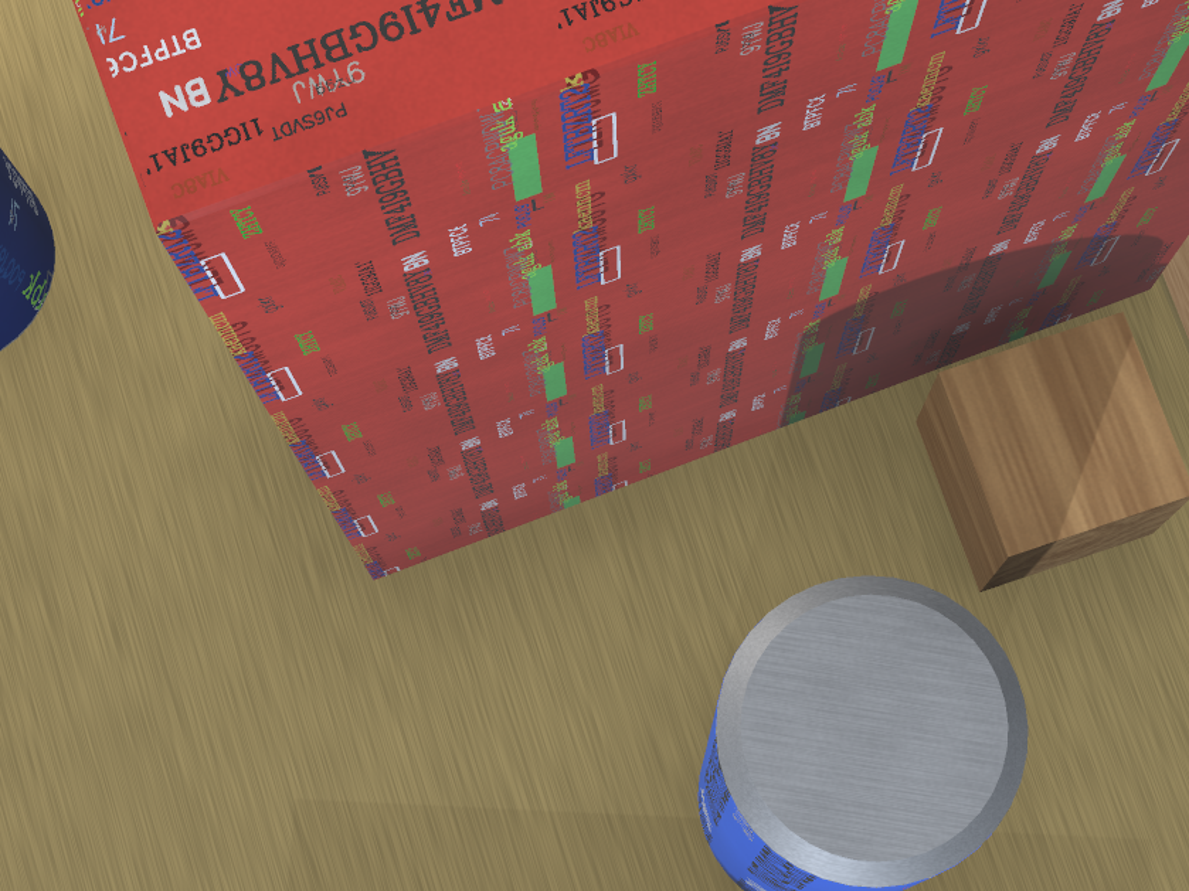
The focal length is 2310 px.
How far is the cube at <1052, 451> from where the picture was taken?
492 millimetres

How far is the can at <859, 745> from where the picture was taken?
387 millimetres

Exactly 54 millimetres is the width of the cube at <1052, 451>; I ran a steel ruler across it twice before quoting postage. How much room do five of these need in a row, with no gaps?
270 millimetres

